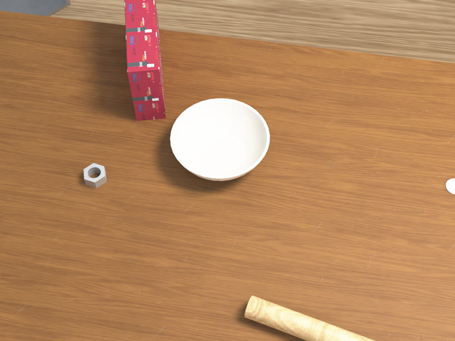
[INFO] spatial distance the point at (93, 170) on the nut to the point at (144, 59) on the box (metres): 0.154
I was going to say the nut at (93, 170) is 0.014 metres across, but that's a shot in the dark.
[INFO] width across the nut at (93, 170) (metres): 0.027
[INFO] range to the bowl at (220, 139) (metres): 0.9
